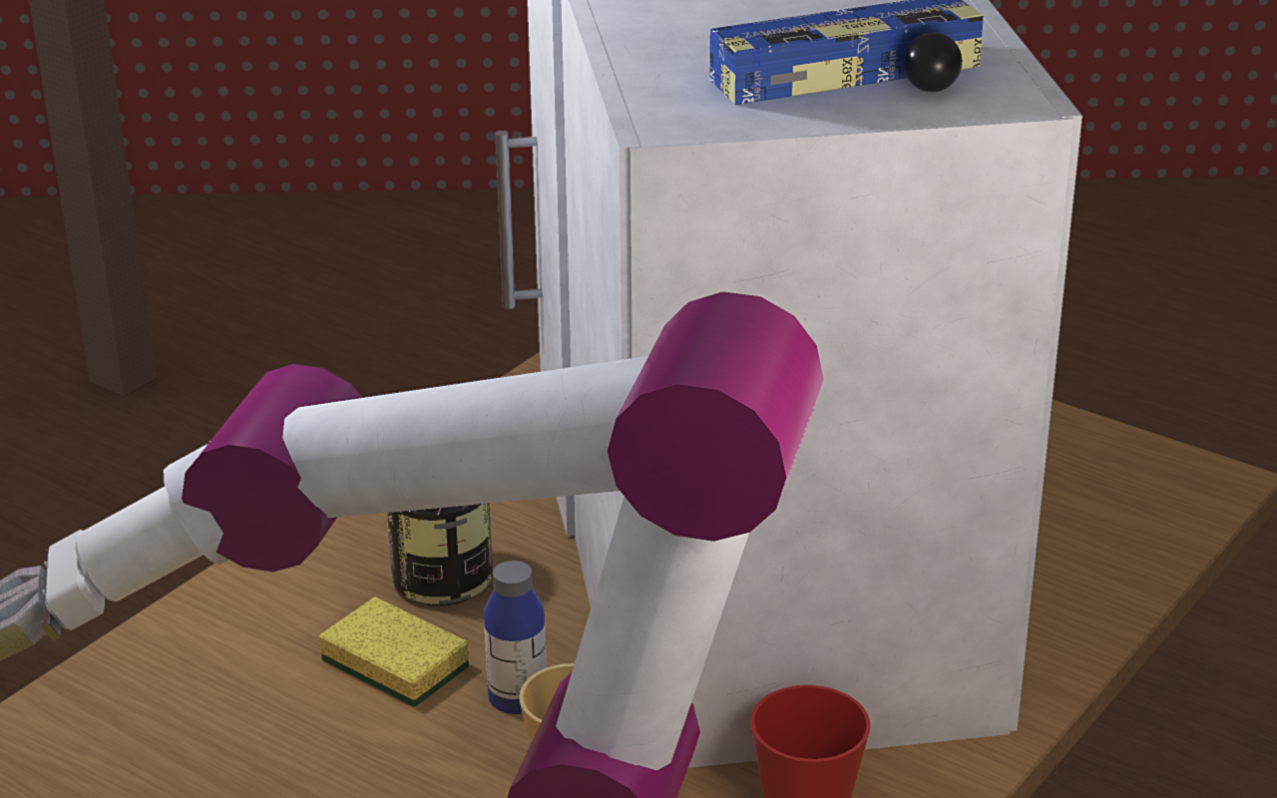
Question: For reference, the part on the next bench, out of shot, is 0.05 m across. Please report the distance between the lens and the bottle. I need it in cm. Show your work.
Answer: Actual size: about 4.6 cm
Edges: (485, 638), (545, 636)
Size in pixels = sqrt((545 - 485)^2 + (638 - 636)^2) = 60 px
Focal length: about 2180 px
Depth = focal length * actual size / size in pixels = 2180 * 4.6 / 60 = 167.1 cm
